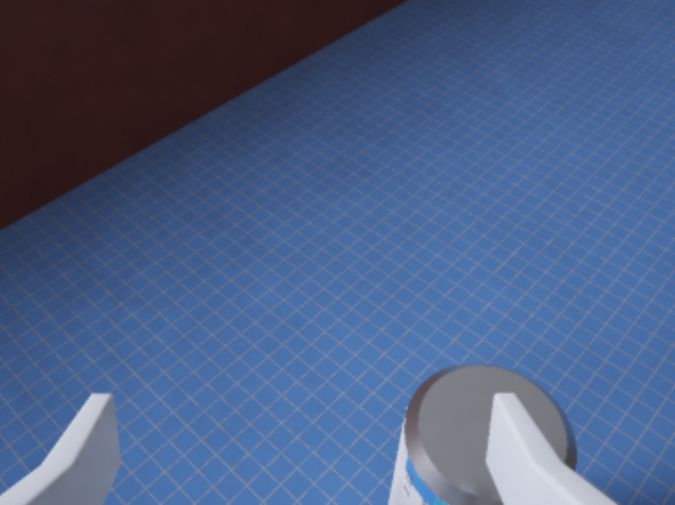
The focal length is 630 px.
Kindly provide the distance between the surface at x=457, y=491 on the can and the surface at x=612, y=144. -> about 40.3 centimeters
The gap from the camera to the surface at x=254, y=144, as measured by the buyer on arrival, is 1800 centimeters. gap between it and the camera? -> About 50.3 centimeters, going by the photo. Is 1800 centimeters a typo?
